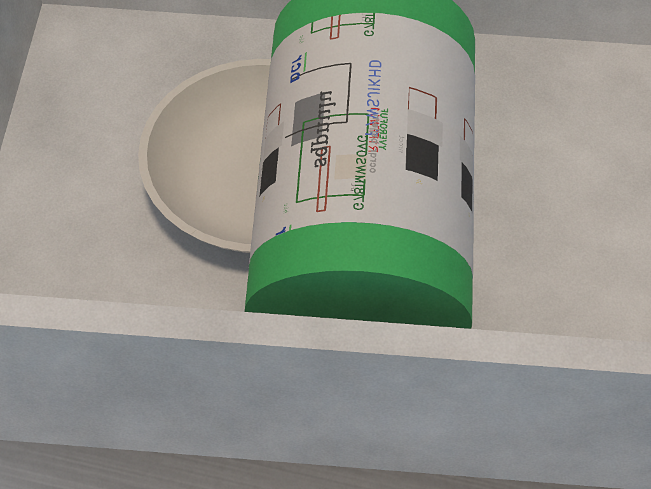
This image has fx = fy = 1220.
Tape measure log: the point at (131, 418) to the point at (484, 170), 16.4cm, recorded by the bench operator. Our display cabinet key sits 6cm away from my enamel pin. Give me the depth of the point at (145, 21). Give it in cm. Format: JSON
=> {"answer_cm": 49.2}
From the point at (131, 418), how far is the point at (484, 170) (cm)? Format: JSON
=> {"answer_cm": 16.4}
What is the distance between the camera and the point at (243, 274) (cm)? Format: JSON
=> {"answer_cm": 42.5}
